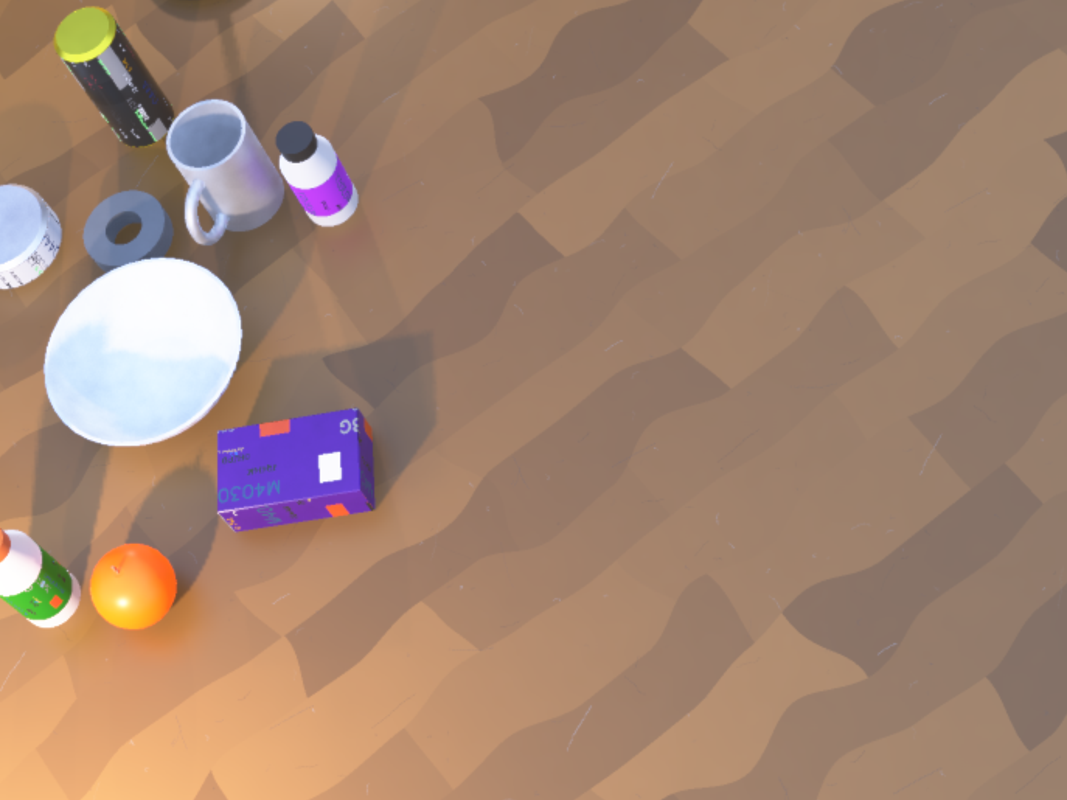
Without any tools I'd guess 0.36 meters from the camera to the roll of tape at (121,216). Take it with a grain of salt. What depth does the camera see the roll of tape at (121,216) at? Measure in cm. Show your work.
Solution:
Real span ≈ 7.2 cm
Endpoints: (85, 240), (168, 216)
Span in pixels = √((168 − 85)² + (240 − 216)²) = 86 px
Focal length ≈ 2060 px
Distance = focal length × real span / span in pixels = 2060 × 7.2 / 86 = 172.5 cm
